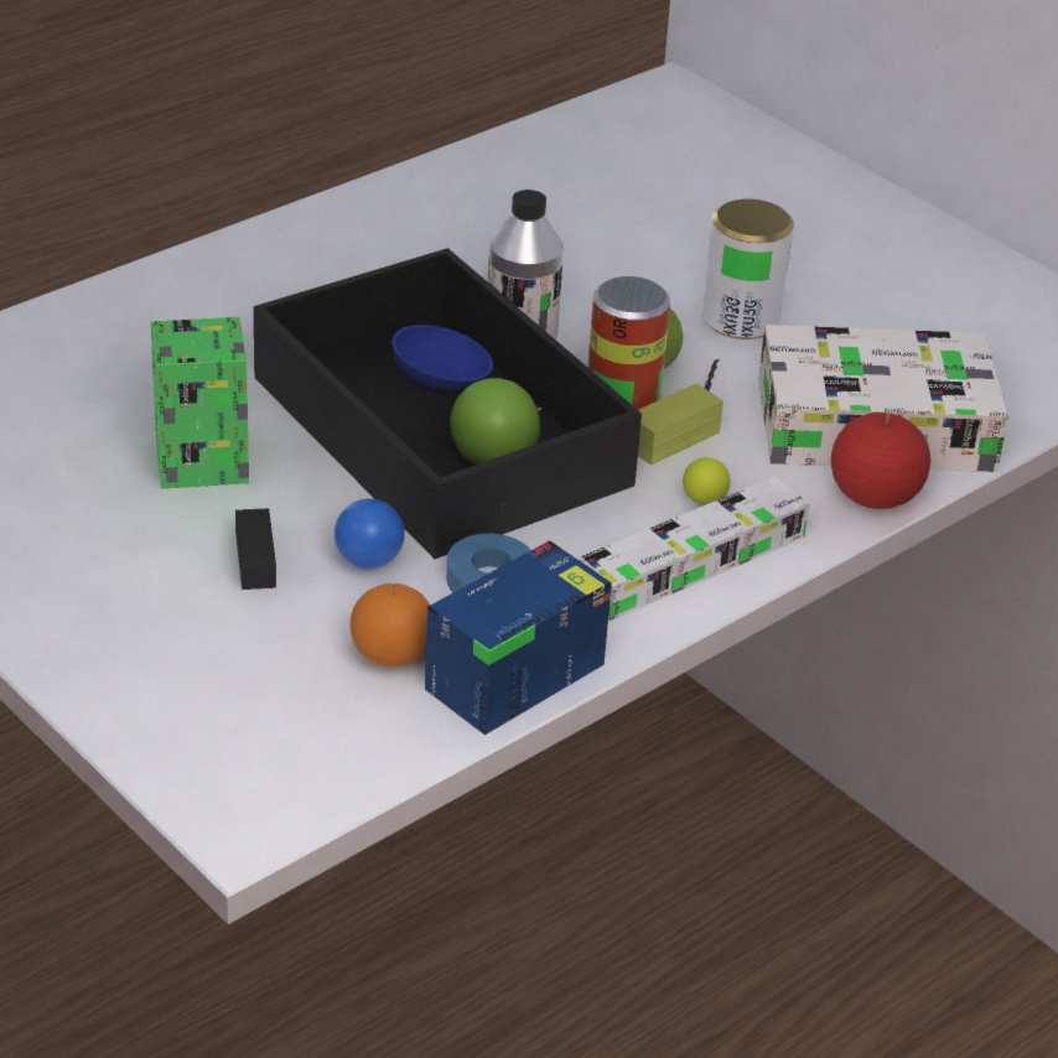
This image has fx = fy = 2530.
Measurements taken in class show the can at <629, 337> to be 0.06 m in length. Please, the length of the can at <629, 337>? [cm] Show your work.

Physical size ≈ 6.0 cm (given)
Answer: 6.0 cm
